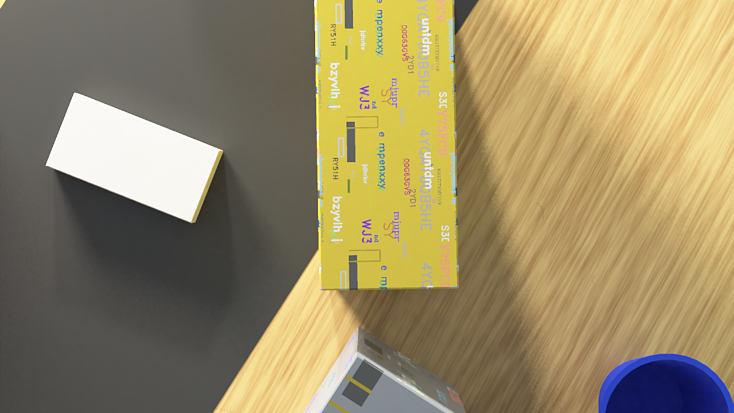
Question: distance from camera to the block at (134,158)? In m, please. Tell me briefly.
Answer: Approximately 1.28m.

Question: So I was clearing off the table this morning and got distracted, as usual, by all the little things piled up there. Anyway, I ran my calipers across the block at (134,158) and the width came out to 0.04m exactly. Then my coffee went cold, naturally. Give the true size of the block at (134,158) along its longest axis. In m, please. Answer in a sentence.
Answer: It's 0.08m long.

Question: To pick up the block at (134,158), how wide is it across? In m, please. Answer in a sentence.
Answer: I'll go with the given 0.04m.

